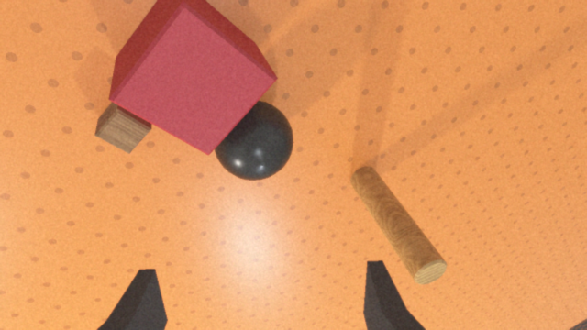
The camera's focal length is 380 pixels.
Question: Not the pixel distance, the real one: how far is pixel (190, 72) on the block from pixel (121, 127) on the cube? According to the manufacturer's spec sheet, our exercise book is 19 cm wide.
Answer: 6 cm

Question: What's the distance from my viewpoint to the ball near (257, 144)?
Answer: 18 cm

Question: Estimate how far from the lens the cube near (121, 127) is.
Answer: 18 cm

